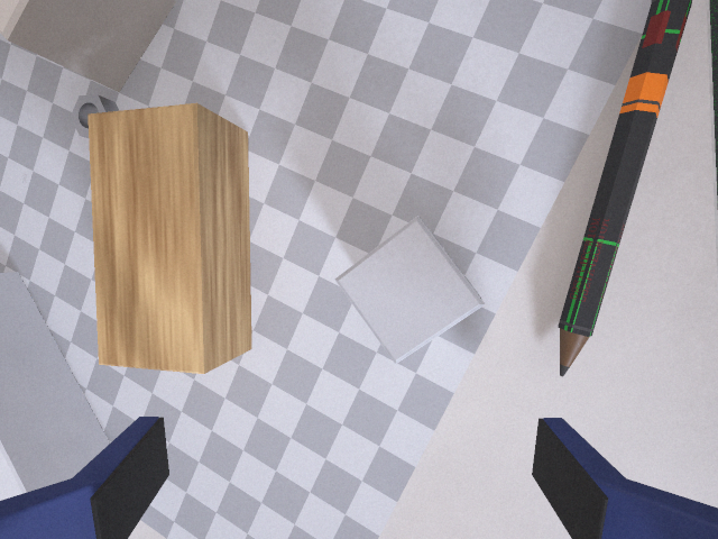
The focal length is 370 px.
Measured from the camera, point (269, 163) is 14.4cm away.
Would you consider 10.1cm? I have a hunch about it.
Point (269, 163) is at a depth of 14.4cm.
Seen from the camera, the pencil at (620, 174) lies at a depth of 10.9cm.
